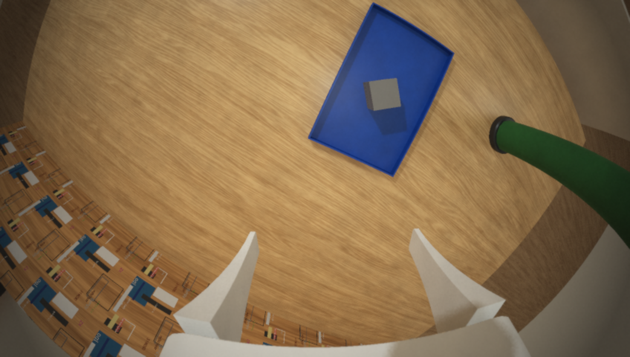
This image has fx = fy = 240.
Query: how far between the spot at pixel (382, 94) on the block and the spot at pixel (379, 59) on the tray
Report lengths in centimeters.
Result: 8.1
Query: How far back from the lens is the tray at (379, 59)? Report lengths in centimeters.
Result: 39.3
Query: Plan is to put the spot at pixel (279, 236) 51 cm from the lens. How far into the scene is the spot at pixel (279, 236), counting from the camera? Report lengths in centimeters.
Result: 52.9
